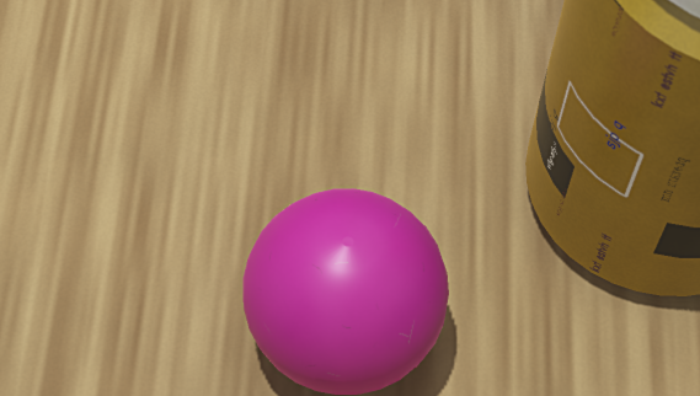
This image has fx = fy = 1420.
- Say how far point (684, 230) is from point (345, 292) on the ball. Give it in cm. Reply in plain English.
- That's roughly 7.1 centimetres.
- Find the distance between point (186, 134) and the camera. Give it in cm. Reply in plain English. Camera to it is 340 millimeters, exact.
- That's 34 centimetres.
